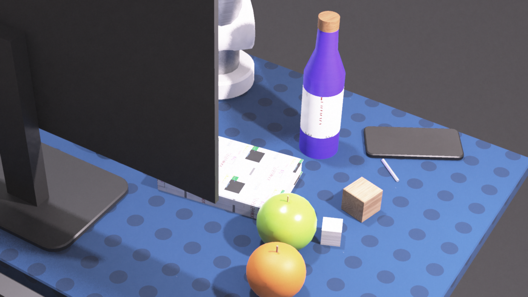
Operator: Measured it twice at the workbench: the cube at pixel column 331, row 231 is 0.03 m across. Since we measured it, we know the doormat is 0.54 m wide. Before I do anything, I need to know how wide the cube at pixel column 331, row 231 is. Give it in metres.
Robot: It's 0.03 m.
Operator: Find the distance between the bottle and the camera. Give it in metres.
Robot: The depth is 1.53 m.
